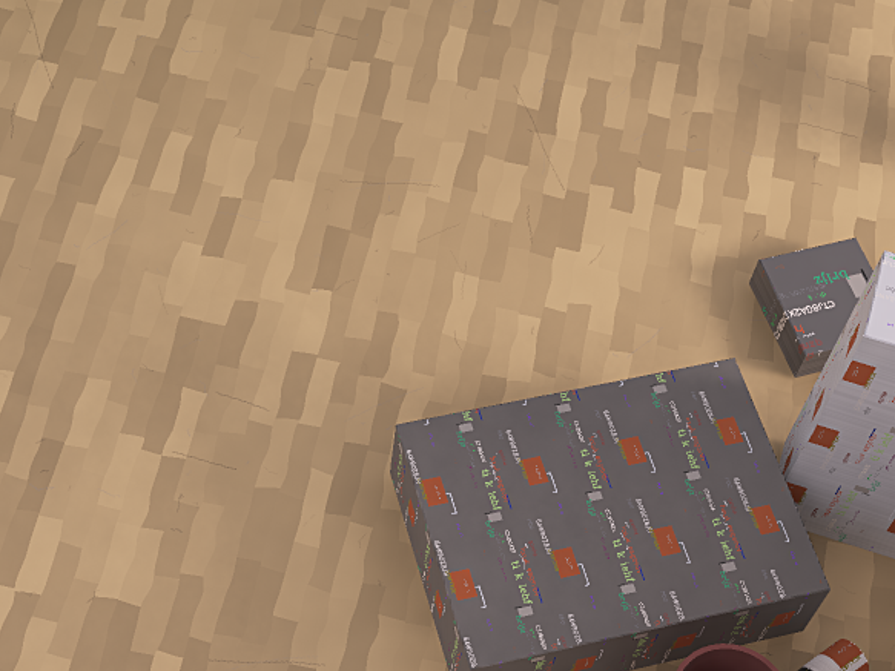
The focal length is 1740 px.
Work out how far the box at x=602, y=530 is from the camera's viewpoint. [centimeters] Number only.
101
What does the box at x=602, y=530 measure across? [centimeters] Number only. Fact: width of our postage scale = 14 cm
22
